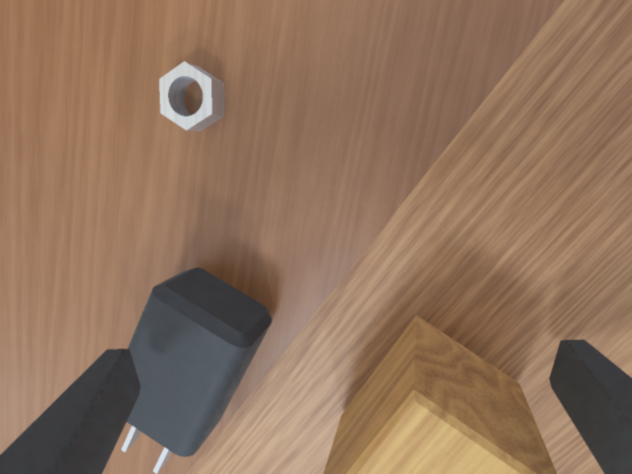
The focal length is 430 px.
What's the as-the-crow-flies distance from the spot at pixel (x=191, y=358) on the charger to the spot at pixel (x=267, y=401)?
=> That's roughly 0.038 m.
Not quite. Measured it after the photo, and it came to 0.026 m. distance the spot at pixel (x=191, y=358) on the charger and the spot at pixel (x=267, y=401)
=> 0.026 m
